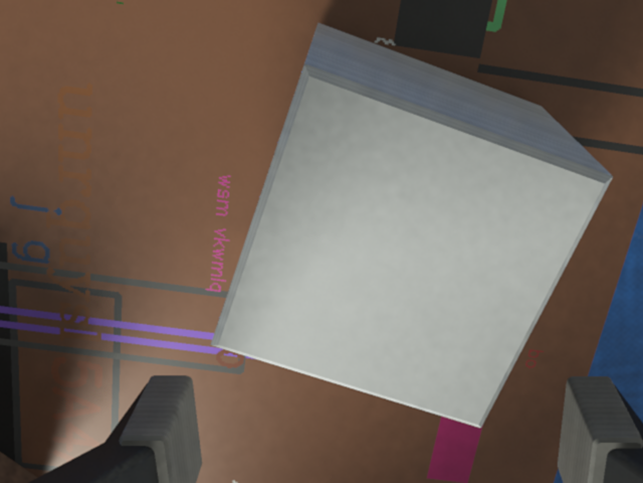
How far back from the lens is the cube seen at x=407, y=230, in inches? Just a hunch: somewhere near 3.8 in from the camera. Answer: 4 in
